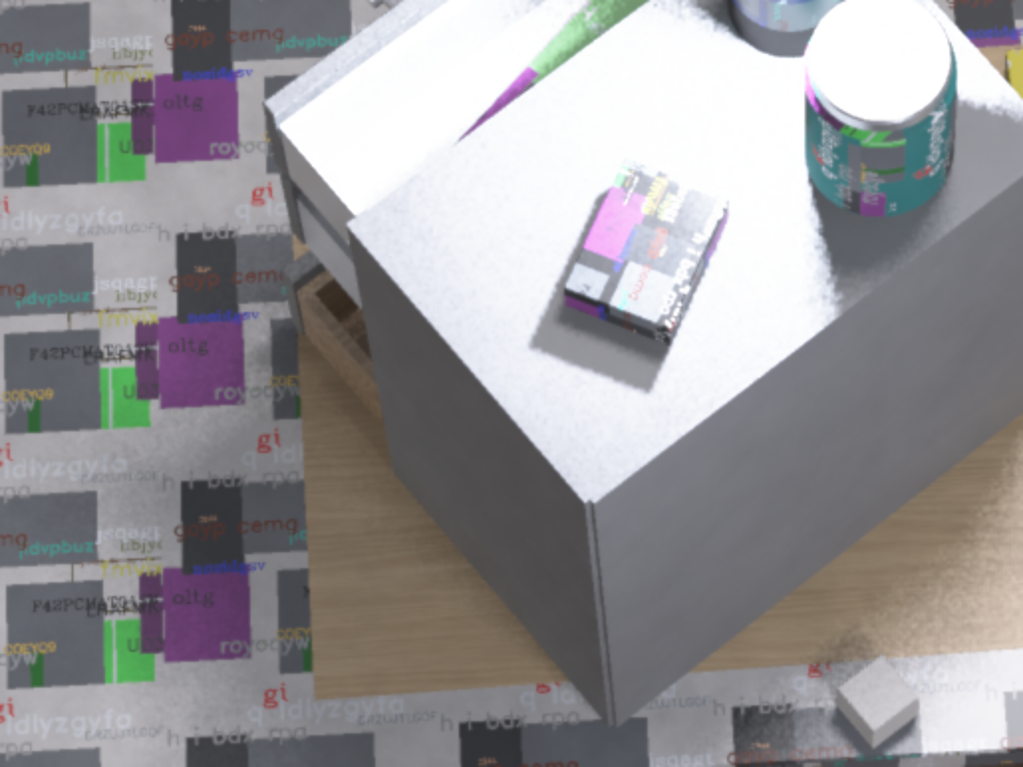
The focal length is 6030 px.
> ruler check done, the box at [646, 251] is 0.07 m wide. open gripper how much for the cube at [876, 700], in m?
0.04 m
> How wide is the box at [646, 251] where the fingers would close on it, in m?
0.07 m
